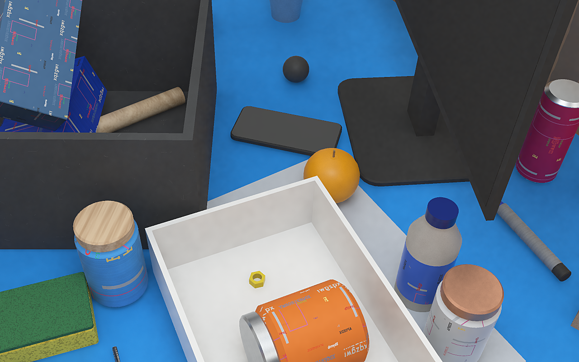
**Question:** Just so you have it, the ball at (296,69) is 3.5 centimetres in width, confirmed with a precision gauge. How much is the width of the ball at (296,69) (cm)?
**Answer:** 3.5 centimetres

